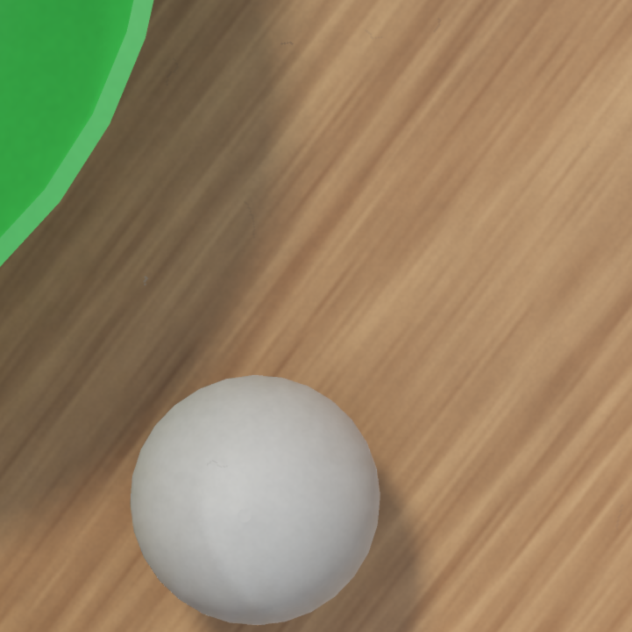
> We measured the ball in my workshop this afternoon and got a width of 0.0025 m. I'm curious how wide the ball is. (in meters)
That 0.0025 m doesn't fit this picture. I'd estimate 0.042 m.
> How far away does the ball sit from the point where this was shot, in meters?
Around 0.307 m
